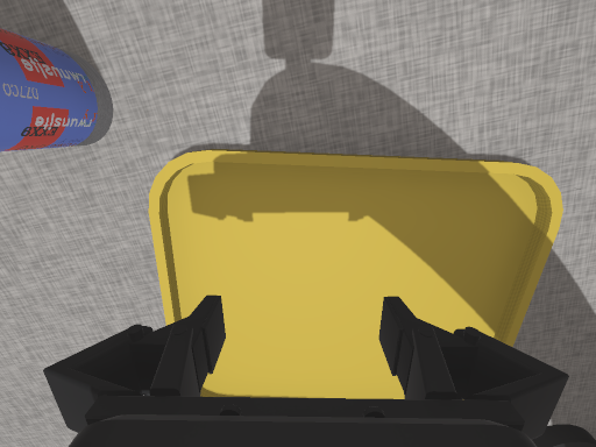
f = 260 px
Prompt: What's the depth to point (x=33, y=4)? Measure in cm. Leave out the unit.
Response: 16

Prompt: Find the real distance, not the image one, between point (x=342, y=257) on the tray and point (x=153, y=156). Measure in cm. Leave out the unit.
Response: 16.1

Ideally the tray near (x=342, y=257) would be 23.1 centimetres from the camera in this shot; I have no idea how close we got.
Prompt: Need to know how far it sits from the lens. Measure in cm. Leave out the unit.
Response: 21.3

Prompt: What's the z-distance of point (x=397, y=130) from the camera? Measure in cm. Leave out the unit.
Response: 18.3

